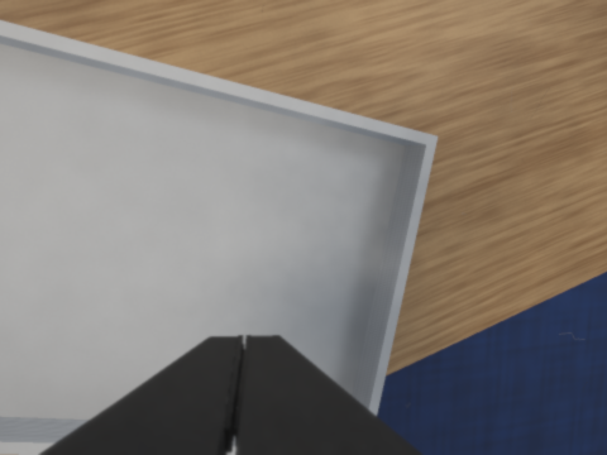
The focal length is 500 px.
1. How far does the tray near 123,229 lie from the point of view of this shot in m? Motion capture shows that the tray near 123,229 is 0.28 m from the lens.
0.28
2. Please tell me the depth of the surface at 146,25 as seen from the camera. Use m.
0.274
